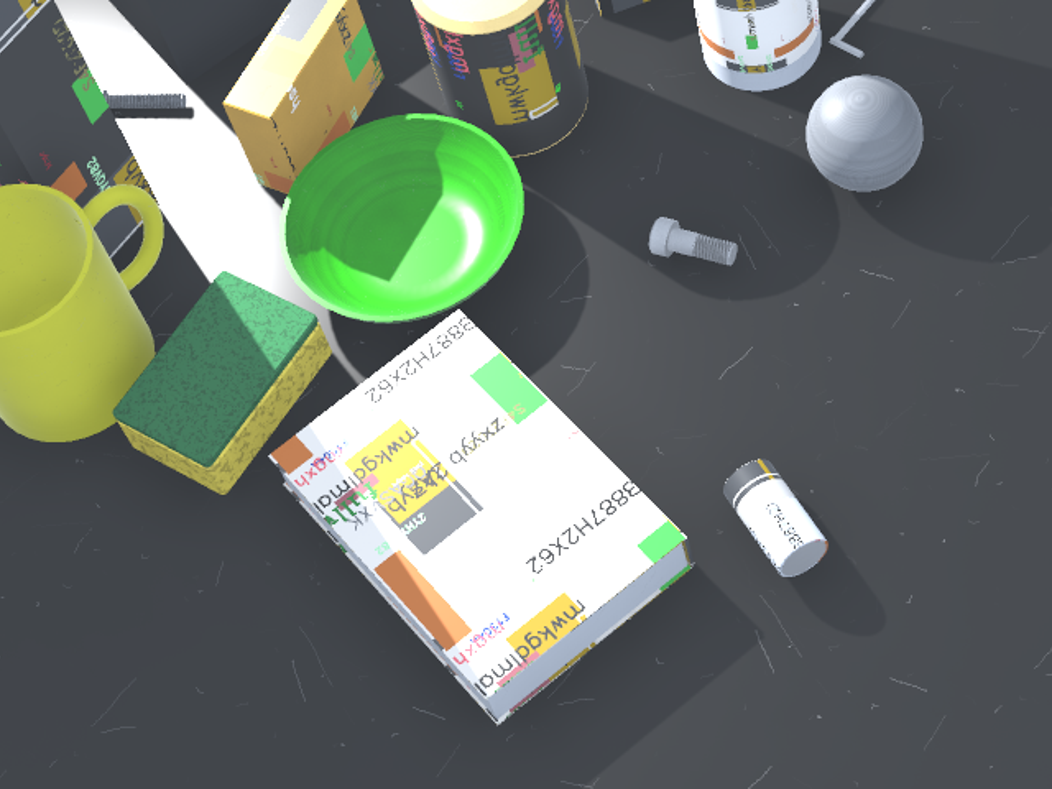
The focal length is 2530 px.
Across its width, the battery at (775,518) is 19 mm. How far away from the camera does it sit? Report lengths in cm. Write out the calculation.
Physical size = 1.9 cm (your figure)
Endpoints: (753, 533), (797, 502)
Size in the image = √((797 - 753)² + (533 - 502)²) = 54 px
Distance from the camera = focal length × physical size / size in the image = 2530 × 1.9 / 54 = 89.0 cm
